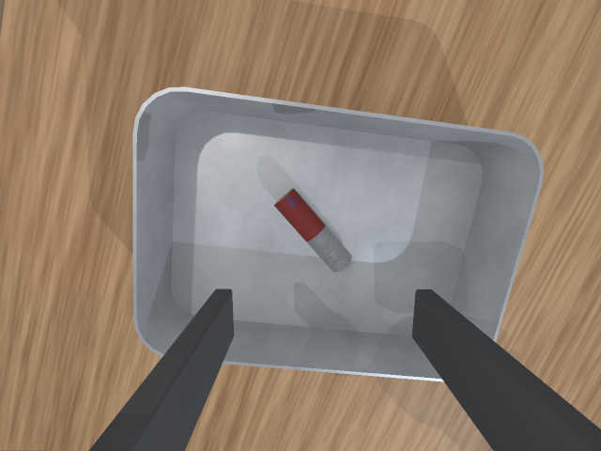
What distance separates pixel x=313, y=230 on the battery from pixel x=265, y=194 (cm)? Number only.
4.5

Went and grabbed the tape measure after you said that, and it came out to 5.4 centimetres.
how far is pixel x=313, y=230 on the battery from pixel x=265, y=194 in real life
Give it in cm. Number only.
5.4

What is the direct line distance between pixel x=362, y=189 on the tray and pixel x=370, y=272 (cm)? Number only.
7.9

